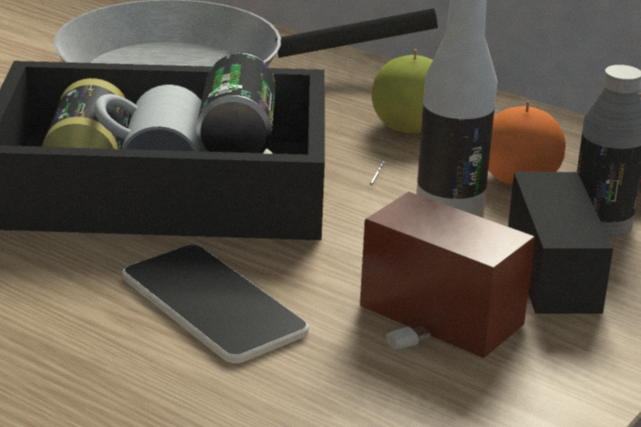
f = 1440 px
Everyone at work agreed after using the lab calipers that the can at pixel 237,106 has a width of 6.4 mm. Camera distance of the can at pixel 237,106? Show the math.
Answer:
6.4 mm can't be right, so I'll go by the picture.
Physical span ≈ 6.4 cm
Edges: (201, 100), (273, 106)
Apparent span = √((273 − 201)² + (106 − 100)²) = 72 px
Distance from the camera = focal length × physical span ÷ apparent span = 1440 × 6.4 ÷ 72 = 128.0 cm
